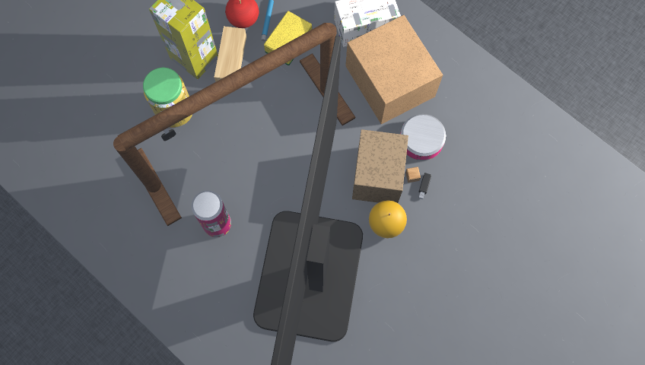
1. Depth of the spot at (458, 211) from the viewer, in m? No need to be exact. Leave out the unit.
1.4
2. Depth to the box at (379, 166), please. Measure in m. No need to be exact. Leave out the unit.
1.3
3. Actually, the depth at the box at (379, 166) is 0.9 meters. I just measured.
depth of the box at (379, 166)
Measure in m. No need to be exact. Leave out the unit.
0.9
